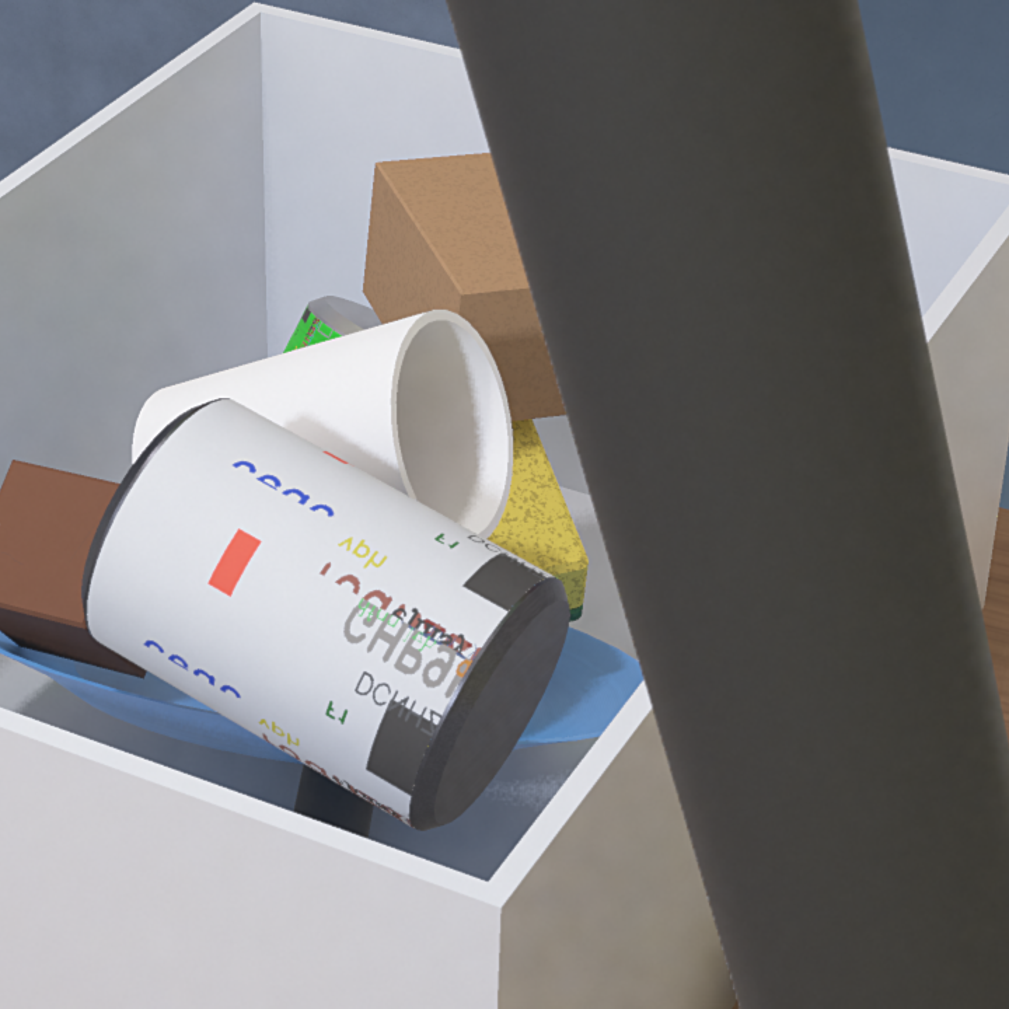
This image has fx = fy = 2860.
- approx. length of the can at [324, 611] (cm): 12.5
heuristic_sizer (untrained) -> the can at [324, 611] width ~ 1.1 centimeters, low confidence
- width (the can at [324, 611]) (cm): 7.2
